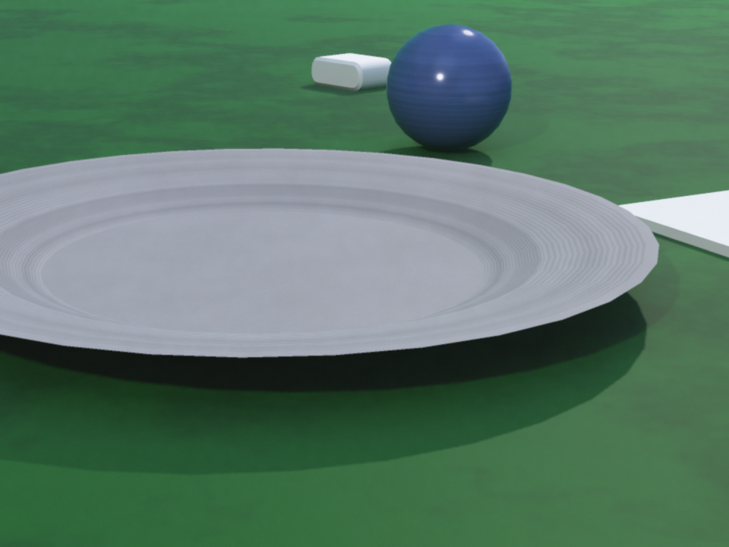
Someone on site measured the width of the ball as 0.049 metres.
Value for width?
Edge to edge, the ball spans 0.049 metres.

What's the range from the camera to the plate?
The camera sees the plate at a depth of 0.377 metres.

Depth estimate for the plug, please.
The range from the camera to the plug is 0.687 metres.

